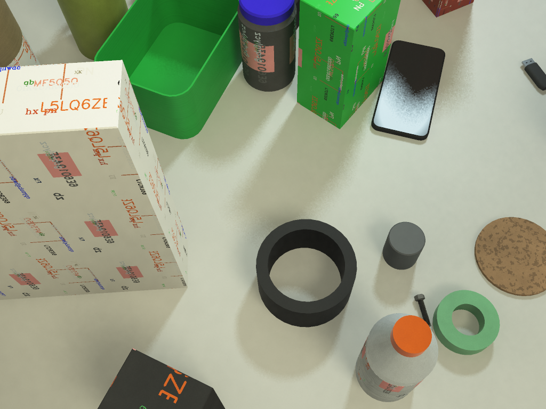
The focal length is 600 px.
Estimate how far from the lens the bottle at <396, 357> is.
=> Approx. 476 millimeters.
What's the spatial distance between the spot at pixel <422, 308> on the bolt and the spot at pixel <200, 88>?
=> Approx. 337 millimeters.
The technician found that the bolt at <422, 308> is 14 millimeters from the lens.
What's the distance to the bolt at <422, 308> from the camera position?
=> It looks closer to 608 millimeters, so I'd double-check that 14 millimeters.
